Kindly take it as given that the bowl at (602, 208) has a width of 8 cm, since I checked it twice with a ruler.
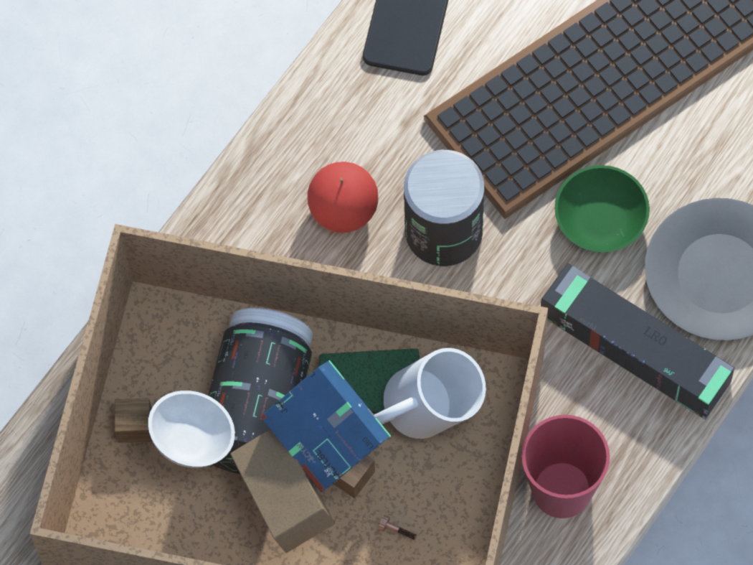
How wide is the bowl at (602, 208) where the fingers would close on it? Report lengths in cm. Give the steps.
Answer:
Physical size ≈ 8.0 cm (as stated)
No estimate is needed, so the answer is 8.0 cm.
